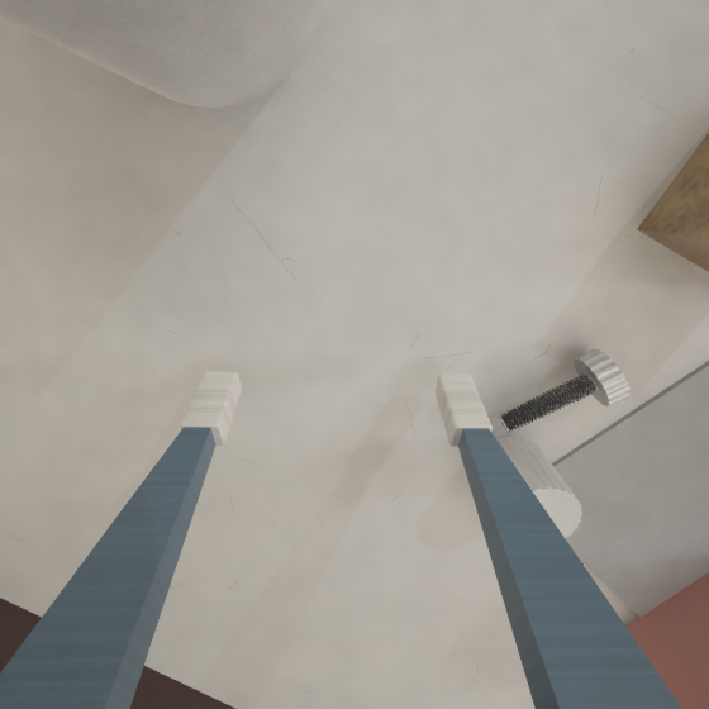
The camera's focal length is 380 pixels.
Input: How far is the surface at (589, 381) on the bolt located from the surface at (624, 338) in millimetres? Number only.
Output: 24
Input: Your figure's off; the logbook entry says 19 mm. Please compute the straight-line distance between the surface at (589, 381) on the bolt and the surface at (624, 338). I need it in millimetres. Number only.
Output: 19
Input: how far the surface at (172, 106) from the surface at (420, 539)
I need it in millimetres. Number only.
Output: 154
